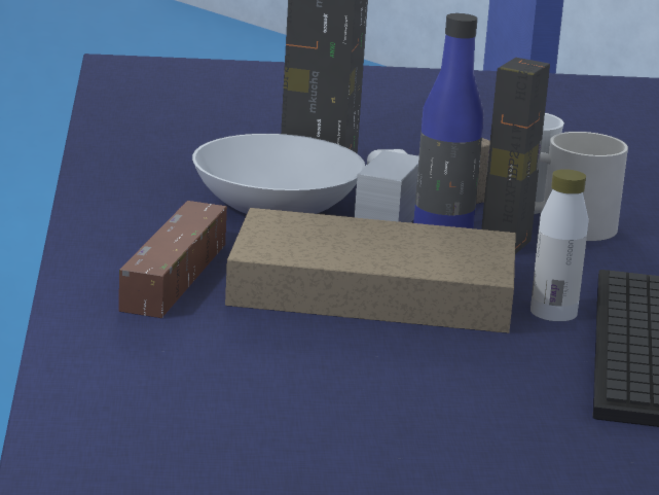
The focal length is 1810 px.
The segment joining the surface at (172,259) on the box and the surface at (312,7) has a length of 40 cm.
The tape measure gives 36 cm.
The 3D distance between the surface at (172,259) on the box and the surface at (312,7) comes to 36 cm.
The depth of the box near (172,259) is 145 cm.
